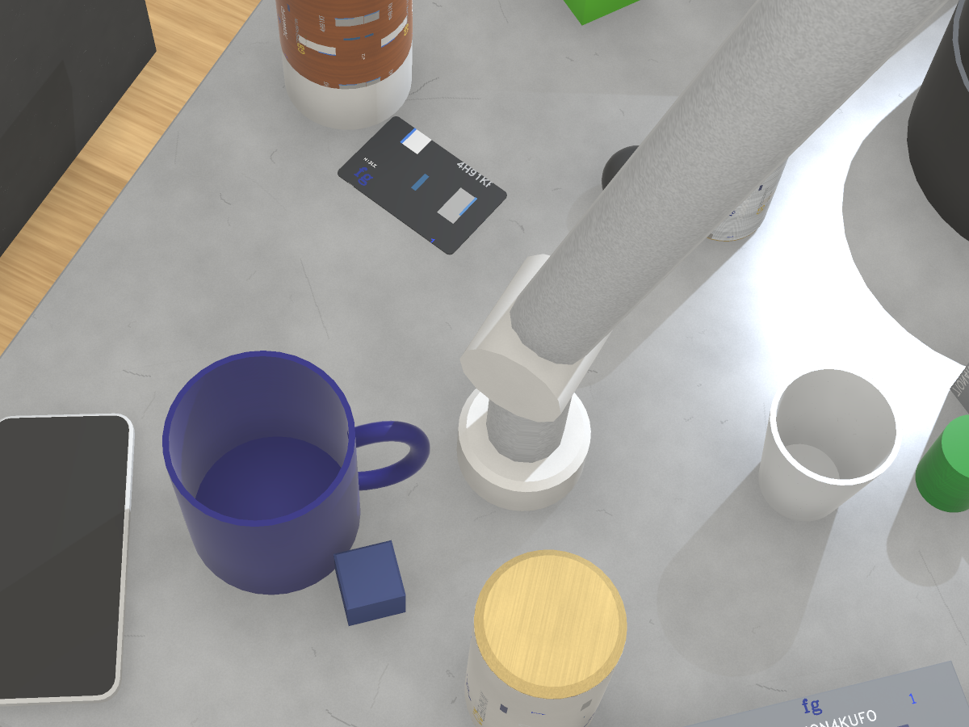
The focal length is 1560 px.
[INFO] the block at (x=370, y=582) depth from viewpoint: 76.8cm.
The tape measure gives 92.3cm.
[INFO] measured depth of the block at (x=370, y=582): 92.3cm.
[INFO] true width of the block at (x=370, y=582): 3.6cm.
